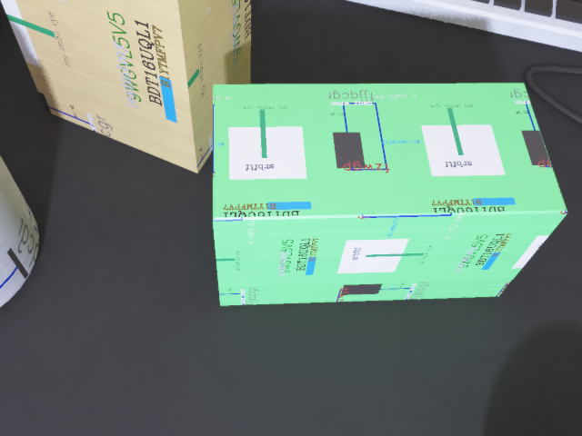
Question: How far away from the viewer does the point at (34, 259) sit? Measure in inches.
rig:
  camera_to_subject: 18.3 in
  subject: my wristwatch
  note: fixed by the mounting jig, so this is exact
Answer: around 11.3 in

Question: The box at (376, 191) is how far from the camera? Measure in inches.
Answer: around 9.2 in

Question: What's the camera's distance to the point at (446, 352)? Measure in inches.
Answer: around 11.2 in

